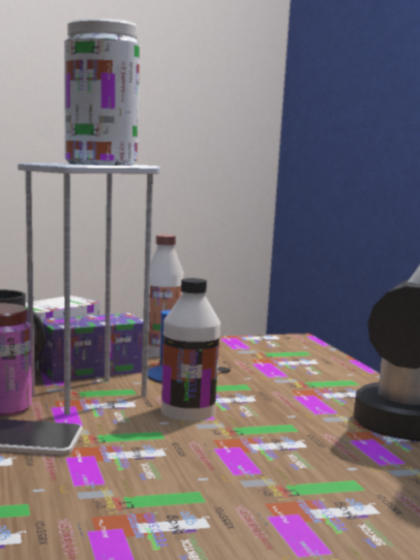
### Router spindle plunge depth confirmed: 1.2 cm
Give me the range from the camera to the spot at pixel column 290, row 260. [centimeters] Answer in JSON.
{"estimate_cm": 454}

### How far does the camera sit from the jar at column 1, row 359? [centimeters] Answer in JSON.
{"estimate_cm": 83.6}

